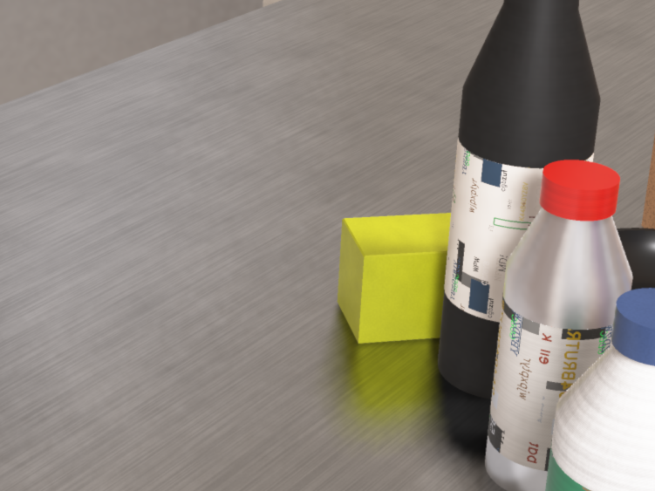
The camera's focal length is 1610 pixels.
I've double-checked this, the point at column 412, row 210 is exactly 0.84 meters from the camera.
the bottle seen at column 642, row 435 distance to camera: 0.468 meters
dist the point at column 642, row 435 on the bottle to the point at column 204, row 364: 0.26 meters
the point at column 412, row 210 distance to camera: 0.84 meters
